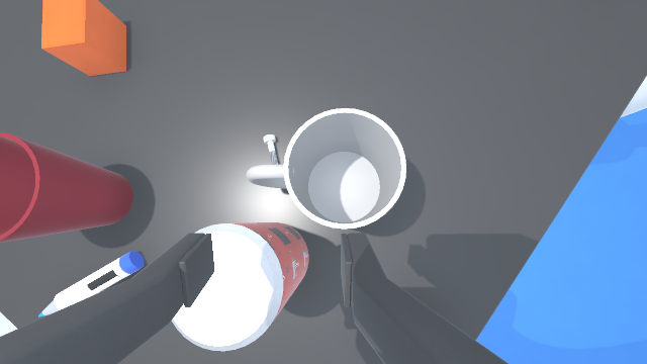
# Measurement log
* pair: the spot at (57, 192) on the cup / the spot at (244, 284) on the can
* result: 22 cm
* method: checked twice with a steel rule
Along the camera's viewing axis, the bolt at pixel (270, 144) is 37.7 cm out.
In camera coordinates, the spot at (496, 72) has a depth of 38.1 cm.
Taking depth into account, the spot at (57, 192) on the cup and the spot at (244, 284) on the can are 22 cm apart.
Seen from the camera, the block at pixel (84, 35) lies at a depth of 35 cm.
